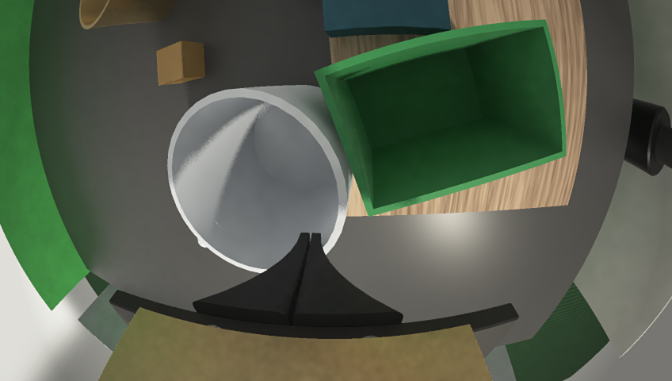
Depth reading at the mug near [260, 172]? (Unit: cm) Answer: 17.5 cm
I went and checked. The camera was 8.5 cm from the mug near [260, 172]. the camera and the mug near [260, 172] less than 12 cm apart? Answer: Yes
